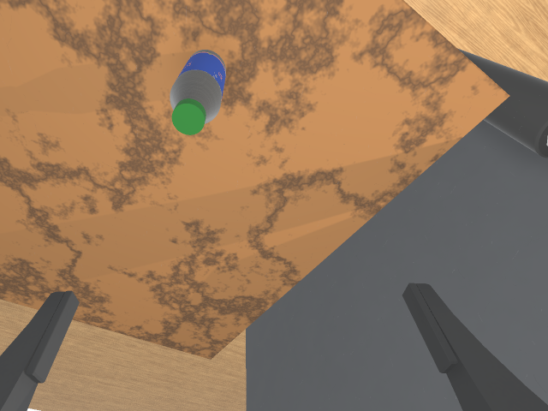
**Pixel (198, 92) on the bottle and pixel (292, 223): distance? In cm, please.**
34.6

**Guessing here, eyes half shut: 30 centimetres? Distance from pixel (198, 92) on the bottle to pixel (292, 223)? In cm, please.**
34.6

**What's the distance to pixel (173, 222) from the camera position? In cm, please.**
55.9

